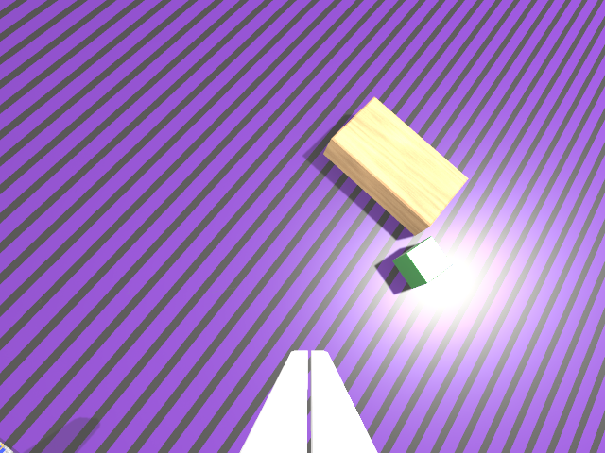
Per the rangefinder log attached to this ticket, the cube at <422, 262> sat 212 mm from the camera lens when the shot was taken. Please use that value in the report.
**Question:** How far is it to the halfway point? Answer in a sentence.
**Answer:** That comes to 106 mm.

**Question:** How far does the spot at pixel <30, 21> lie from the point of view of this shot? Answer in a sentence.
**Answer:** It's 230 mm away.

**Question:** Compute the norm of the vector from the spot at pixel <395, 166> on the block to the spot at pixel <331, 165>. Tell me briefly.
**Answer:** Straight line: 36 mm.

